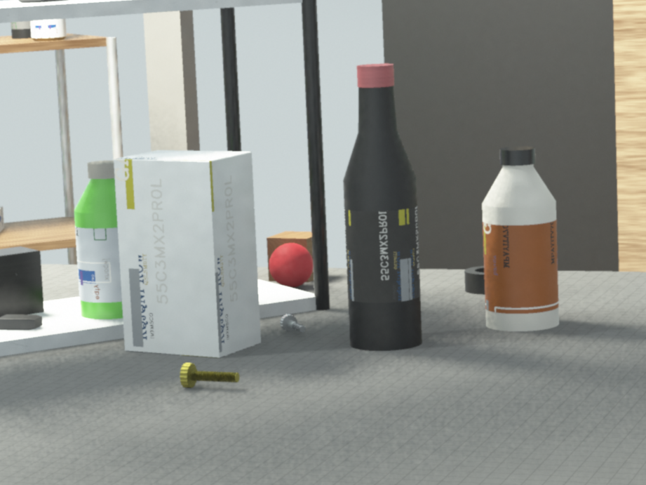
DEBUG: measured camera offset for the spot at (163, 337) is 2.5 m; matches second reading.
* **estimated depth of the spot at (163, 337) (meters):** 2.5
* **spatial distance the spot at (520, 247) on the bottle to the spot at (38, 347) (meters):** 0.6
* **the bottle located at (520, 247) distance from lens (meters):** 2.5
